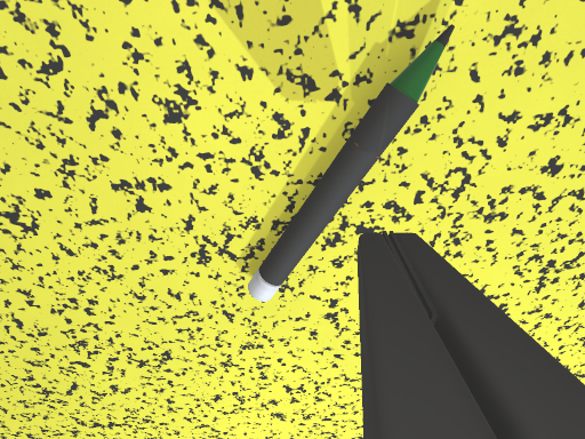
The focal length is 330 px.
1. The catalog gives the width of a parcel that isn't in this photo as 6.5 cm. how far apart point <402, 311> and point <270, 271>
In the real scene, point <402, 311> and point <270, 271> are separated by 7.5 cm, point to point.
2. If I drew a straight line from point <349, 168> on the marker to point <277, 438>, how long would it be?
Between point <349, 168> on the marker and point <277, 438>, the distance is 21.4 cm.
